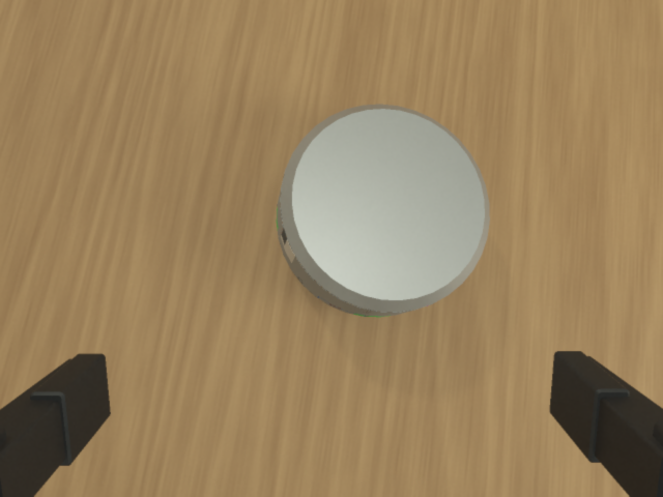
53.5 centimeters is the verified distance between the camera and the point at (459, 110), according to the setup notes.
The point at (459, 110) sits 53.5 centimeters from the camera.
